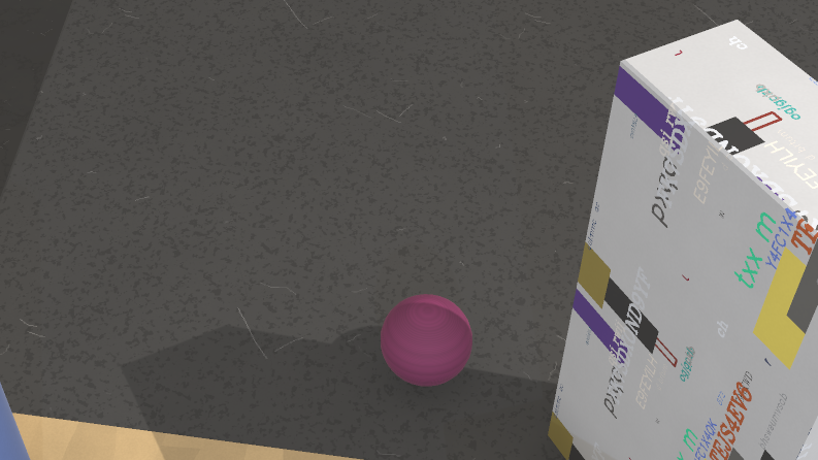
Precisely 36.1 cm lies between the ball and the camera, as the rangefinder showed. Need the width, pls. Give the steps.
Distance from the camera ~ 36.1 cm (your figure)
Edges: (381, 340), (471, 340)
Span in pixels = 471 - 381 = 90 px
Focal length ~ 1150 px
Actual span = distance from the camera * span in pixels / focal length = 36.1 * 90 / 1150 = 2.8 cm
